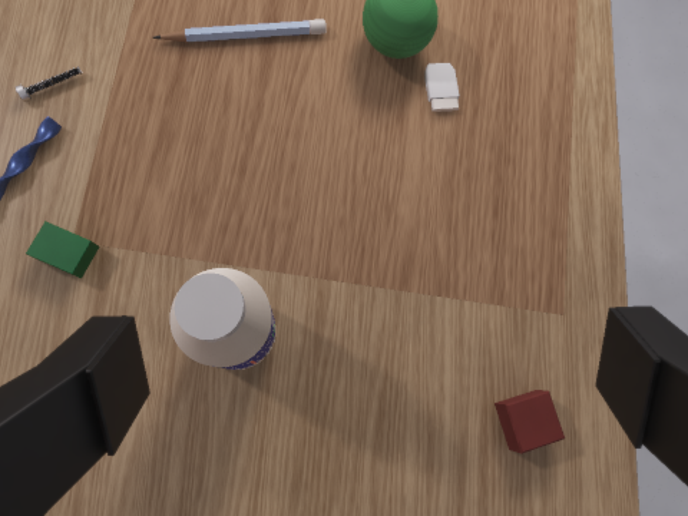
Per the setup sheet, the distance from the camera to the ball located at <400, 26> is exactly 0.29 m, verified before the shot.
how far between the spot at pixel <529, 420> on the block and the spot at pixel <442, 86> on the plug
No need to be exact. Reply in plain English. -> 0.19 m
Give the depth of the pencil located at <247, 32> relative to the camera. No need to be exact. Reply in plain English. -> That's 0.31 m.
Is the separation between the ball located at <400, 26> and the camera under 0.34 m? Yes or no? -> Yes
